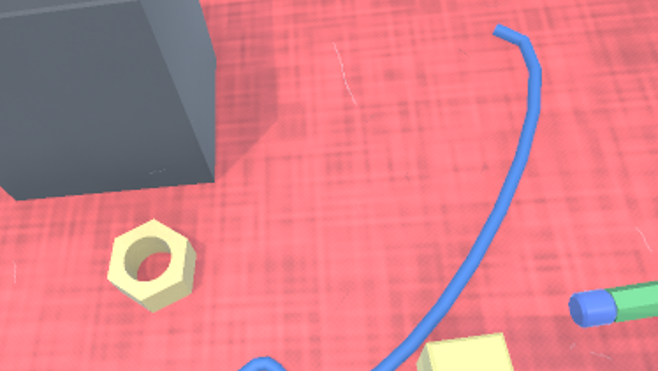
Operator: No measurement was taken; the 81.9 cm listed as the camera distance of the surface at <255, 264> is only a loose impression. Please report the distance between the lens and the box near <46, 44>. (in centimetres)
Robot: 14.8
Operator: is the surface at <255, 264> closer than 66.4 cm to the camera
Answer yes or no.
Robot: yes
